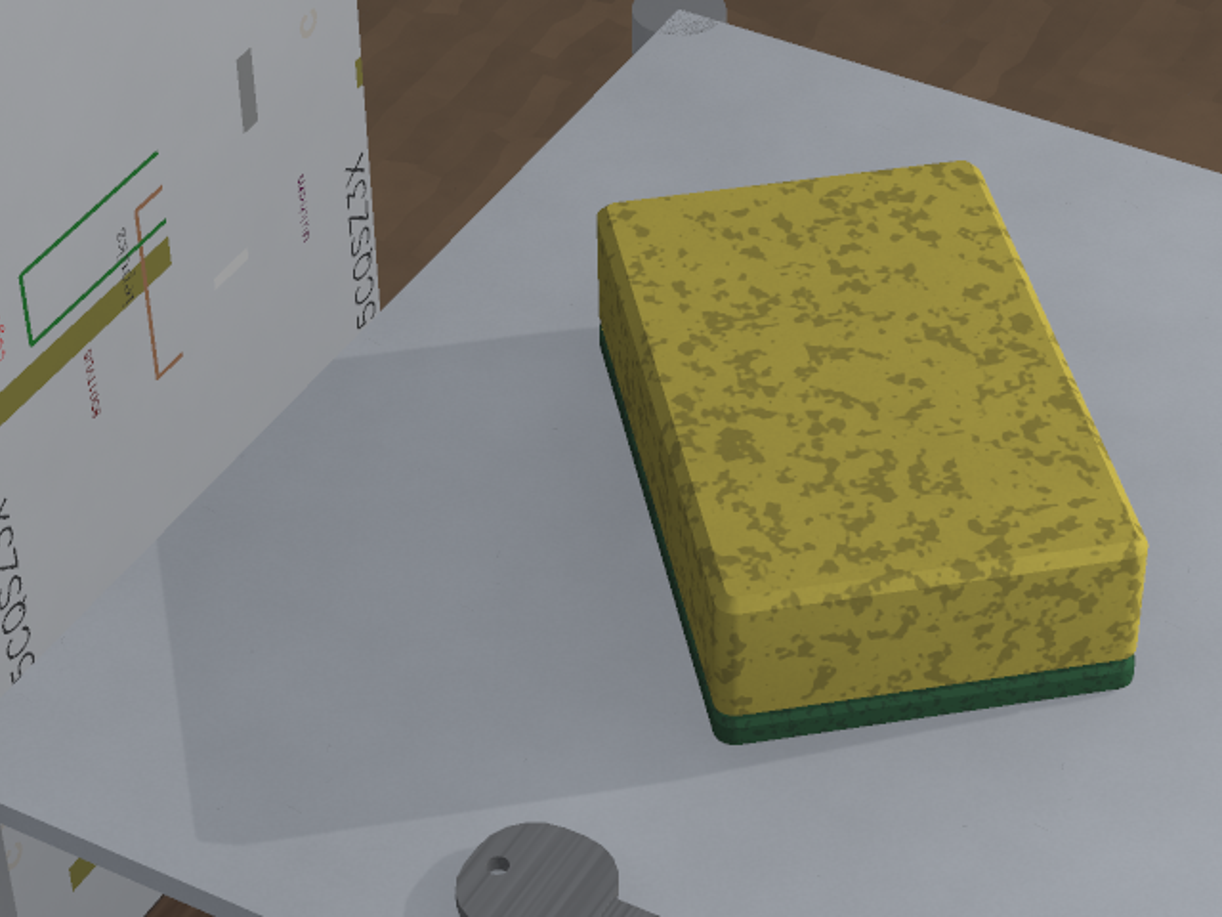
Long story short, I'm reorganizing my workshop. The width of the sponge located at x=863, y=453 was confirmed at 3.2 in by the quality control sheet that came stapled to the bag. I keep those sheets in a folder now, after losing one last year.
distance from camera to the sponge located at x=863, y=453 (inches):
23.7
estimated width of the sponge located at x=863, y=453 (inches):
3.2
